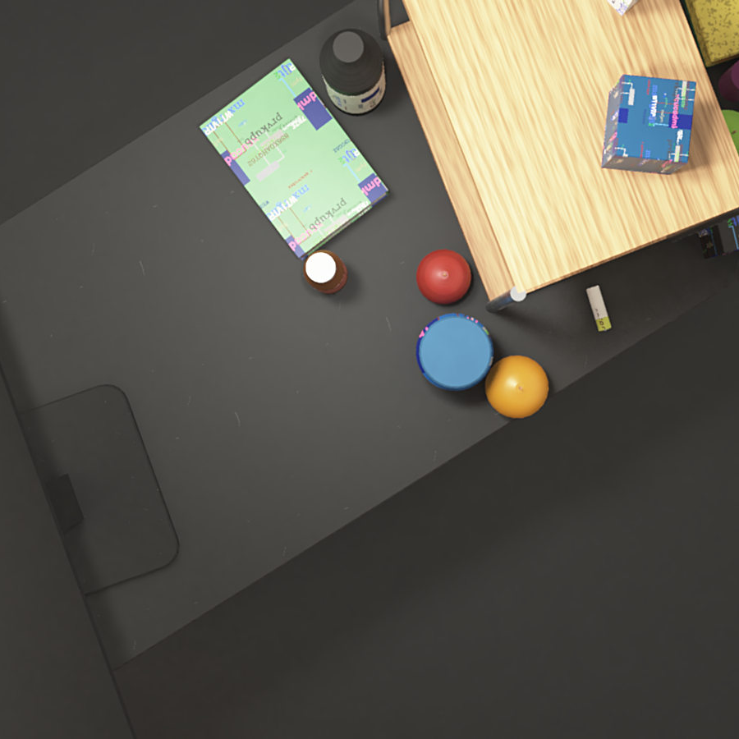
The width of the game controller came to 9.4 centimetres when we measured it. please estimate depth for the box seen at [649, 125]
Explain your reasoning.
Actual size ≈ 6.9 cm
Edge pixels: (606, 120), (690, 129)
Size in the image = sqrt((690 - 606)^2 + (129 - 120)^2) = 84 px
Focal length ≈ 990 px
Distance from the camera = focal length * actual size / size in the image = 990 * 6.9 / 84 = 81.3 cm
